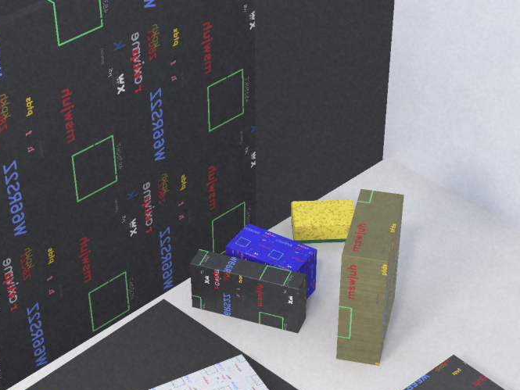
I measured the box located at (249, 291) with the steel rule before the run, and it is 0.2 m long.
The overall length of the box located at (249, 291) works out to 0.2 m.
